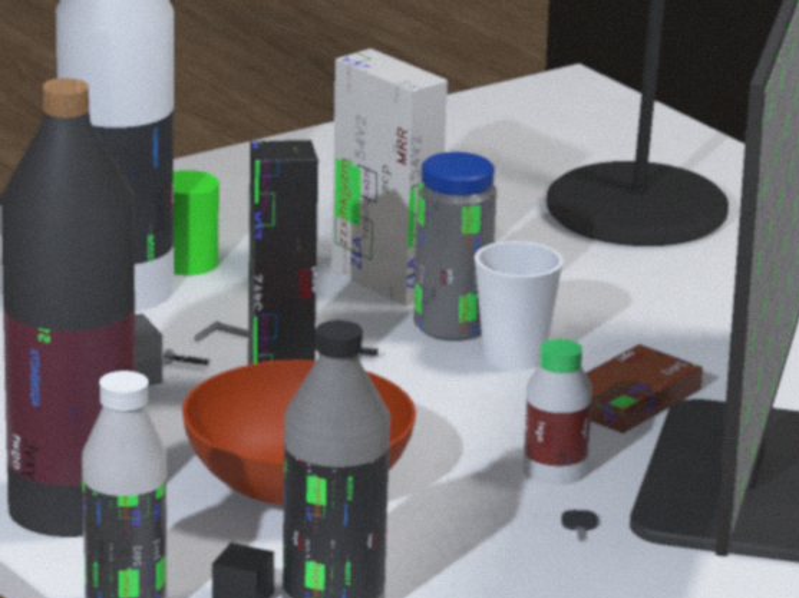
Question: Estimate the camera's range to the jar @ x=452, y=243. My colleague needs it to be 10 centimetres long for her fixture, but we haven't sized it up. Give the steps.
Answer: Physical size: about 14.5 cm
Edges: (452, 340), (458, 153)
Size in the image = sqrt((458 - 452)^2 + (340 - 153)^2) = 187 px
Focal length: about 3460 px
Distance from the camera = focal length * physical size / size in the image = 3460 * 14.5 / 187 = 268.3 cm
